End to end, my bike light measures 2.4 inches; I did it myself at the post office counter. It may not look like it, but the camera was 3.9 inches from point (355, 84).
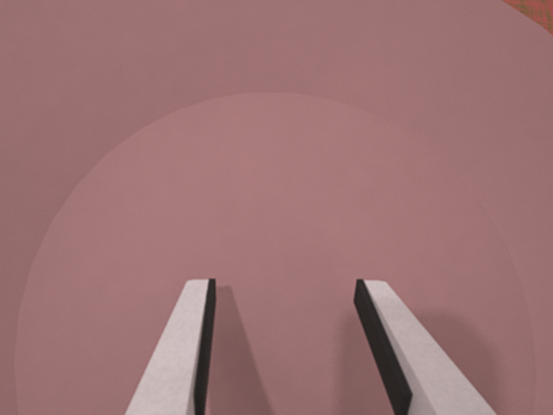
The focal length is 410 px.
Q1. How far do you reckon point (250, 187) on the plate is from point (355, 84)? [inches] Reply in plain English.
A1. Measured in 3D, the distance from point (250, 187) on the plate to point (355, 84) is 1.4 inches.

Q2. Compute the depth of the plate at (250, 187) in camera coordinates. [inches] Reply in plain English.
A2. The camera is separated from the plate at (250, 187) by 3.5 inches.

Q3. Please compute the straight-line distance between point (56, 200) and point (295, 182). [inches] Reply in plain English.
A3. Straight-line distance, point (56, 200) to point (295, 182): 2 inches.

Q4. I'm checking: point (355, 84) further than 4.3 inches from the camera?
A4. no

